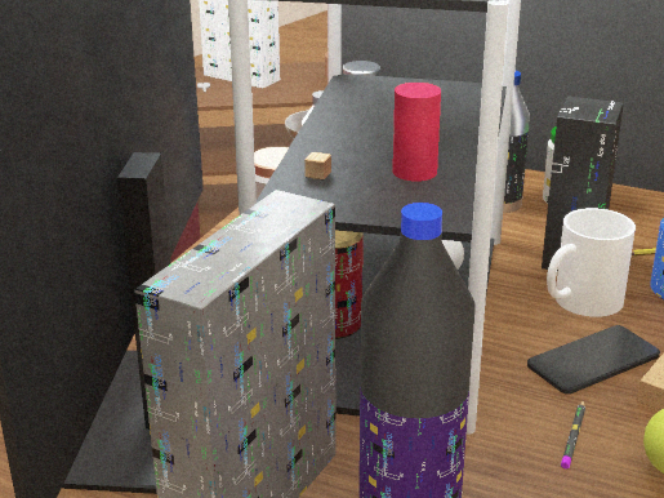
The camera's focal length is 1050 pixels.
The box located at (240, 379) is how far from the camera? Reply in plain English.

The range from the camera to the box located at (240, 379) is 811 mm.

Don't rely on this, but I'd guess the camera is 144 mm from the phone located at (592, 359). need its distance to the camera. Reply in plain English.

The phone located at (592, 359) sits 1140 mm from the camera.

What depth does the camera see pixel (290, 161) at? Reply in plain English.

The camera is separated from pixel (290, 161) by 1090 mm.

